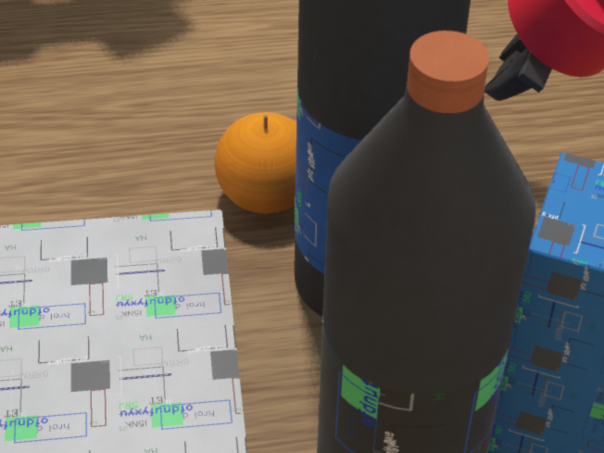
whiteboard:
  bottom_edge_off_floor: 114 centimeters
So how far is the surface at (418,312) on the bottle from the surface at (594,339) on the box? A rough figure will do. roughly 11 centimeters
